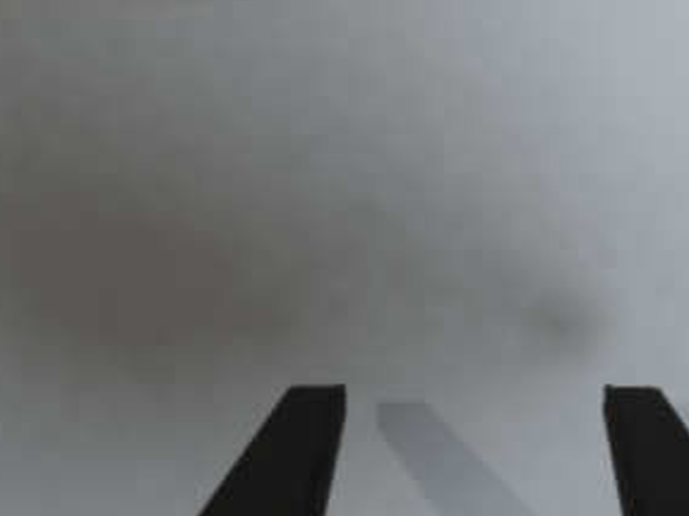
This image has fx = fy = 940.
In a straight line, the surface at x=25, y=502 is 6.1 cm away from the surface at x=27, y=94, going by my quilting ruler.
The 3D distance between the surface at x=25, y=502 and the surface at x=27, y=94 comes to 6.1 cm.
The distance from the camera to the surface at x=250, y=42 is 10.6 cm.
